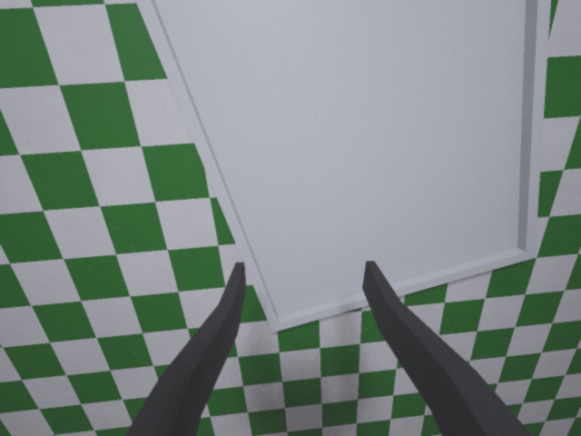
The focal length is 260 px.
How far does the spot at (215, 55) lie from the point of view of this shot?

0.16 m.

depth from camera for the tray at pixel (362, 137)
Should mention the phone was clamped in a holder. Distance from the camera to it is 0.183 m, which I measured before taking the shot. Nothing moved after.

0.183 m.

